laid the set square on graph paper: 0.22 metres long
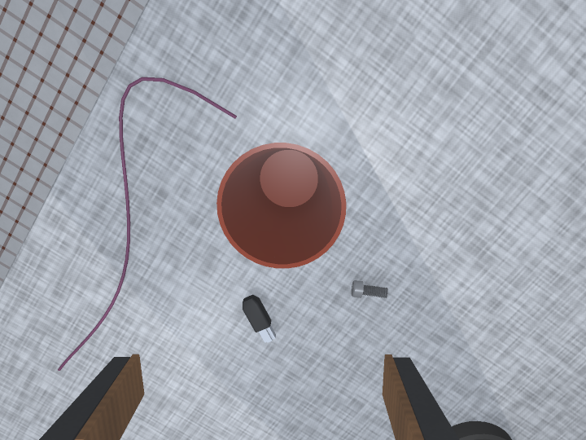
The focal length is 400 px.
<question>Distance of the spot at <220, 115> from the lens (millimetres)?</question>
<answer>~337 millimetres.</answer>
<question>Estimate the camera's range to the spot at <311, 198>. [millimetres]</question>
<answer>~347 millimetres.</answer>
